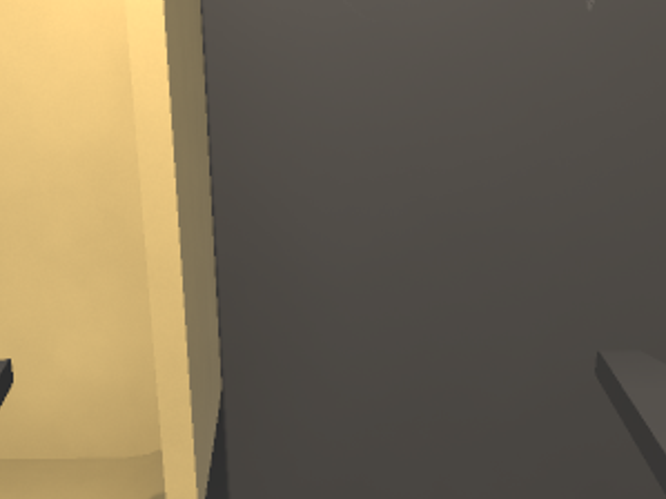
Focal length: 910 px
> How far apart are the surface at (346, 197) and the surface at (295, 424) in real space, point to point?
approximately 8.2cm
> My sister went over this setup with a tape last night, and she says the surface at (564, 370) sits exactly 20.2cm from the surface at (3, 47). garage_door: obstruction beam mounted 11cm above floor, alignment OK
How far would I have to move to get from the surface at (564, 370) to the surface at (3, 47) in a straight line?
20.2cm
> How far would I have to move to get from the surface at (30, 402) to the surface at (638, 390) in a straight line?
approximately 23.1cm
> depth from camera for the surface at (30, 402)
approximately 30cm
